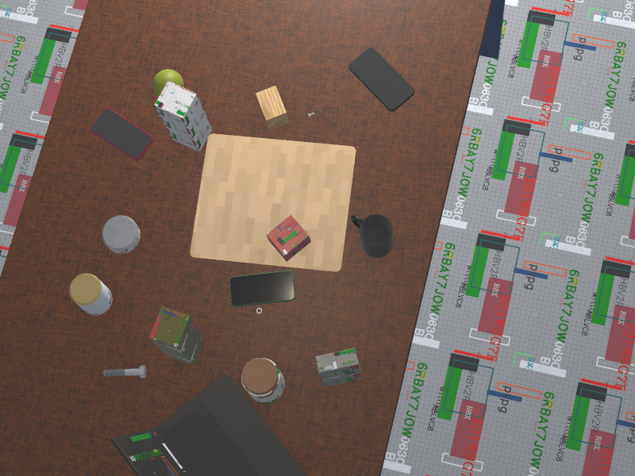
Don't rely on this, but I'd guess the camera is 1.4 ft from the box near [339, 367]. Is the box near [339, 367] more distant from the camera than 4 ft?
Yes

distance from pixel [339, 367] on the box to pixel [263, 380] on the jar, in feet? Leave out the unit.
0.6

